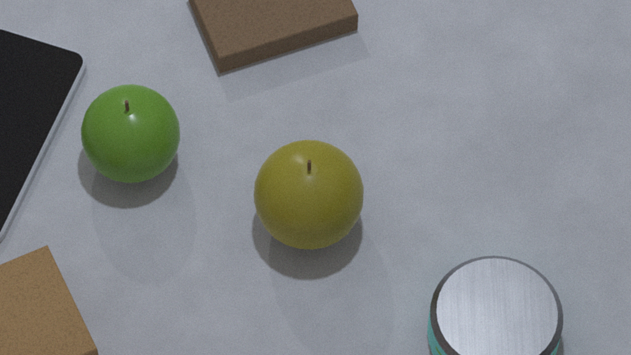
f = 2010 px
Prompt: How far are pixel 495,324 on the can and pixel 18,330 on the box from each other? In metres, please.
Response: about 0.3 m

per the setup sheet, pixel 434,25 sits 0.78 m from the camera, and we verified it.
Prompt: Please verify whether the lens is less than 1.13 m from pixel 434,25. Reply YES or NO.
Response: YES

